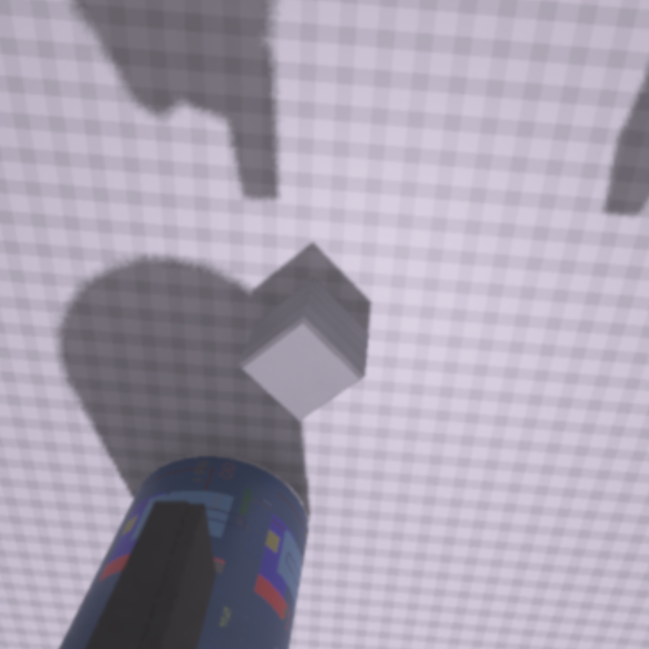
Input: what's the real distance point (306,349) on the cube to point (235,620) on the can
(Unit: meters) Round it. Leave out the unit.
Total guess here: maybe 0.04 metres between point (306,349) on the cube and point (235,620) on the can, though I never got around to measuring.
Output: 0.06
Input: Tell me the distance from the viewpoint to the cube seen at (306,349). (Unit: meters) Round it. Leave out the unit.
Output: 0.15
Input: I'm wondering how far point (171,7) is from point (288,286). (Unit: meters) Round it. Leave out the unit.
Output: 0.07
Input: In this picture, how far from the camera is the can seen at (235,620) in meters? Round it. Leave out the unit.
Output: 0.15
